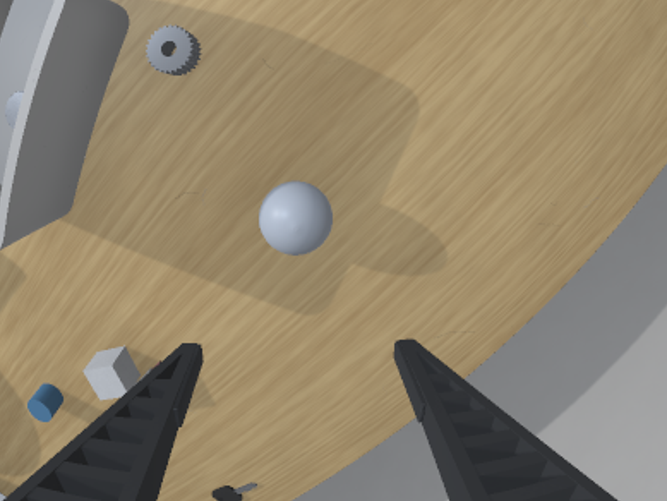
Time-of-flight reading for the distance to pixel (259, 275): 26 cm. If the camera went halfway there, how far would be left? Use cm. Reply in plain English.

That comes to 13 cm.

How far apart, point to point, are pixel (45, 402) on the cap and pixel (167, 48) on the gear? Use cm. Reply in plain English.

27 cm

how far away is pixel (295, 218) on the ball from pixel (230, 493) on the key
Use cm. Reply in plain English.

It comes to 27 cm.

